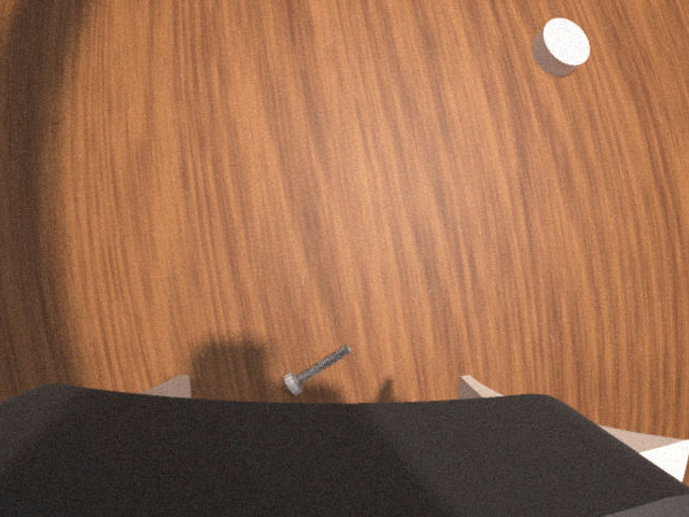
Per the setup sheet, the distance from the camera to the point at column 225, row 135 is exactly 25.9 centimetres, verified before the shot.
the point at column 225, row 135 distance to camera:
25.9 centimetres.
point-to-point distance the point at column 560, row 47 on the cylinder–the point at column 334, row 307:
22.3 centimetres.
